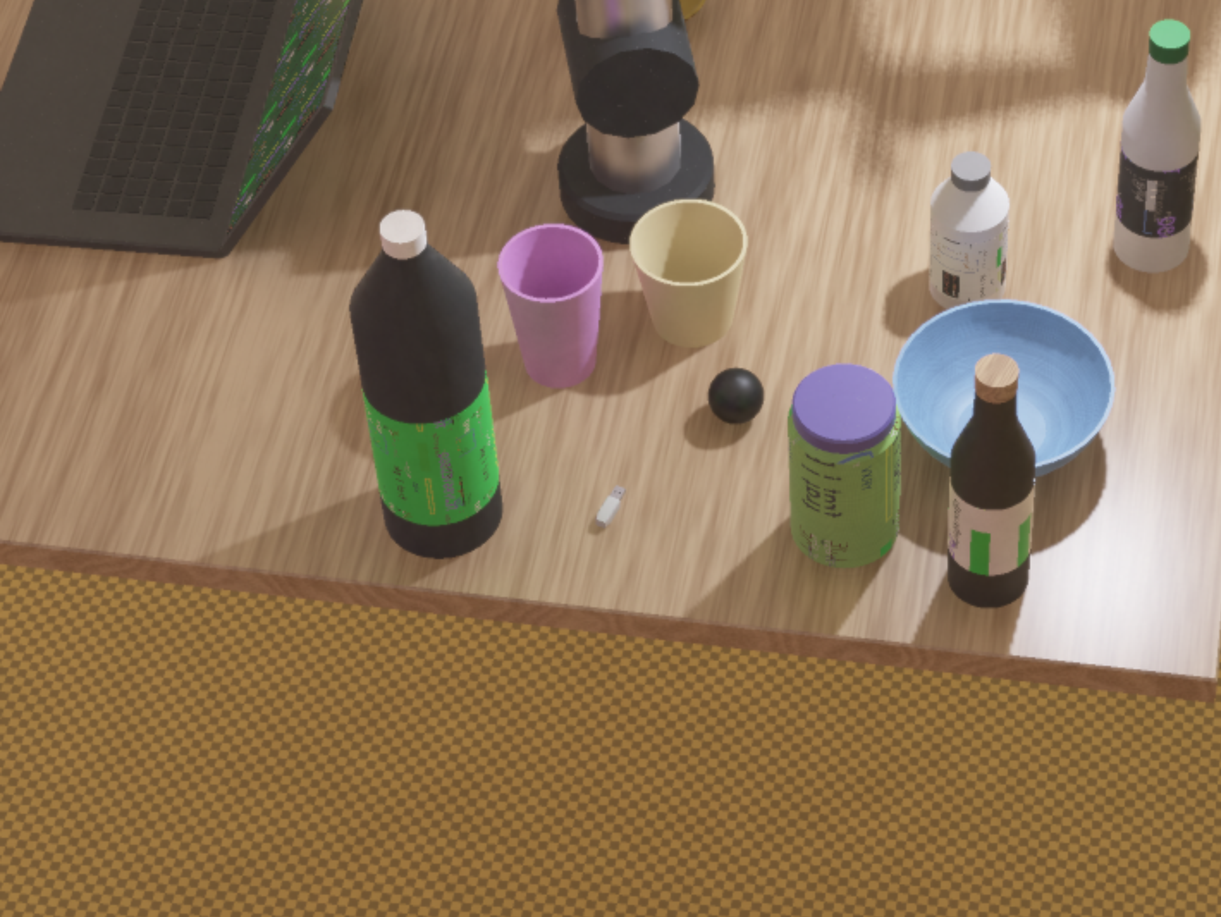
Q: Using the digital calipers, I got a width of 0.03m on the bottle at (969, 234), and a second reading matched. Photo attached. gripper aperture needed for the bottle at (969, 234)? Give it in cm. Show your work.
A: Physical span = 3.0 cm (your figure)
There's nothing to calculate: the width is 3.0 cm.
